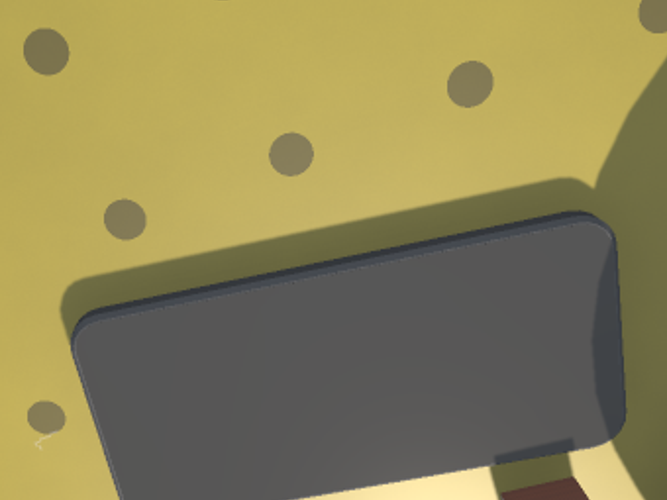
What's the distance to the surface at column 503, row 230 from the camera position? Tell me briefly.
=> The z-distance from the camera to the surface at column 503, row 230 is 230 mm.
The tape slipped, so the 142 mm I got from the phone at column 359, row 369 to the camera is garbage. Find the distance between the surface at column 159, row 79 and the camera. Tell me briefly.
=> The range from the camera to the surface at column 159, row 79 is 208 mm.
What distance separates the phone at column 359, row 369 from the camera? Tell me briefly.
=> The distance from the camera to the phone at column 359, row 369 is 237 mm.
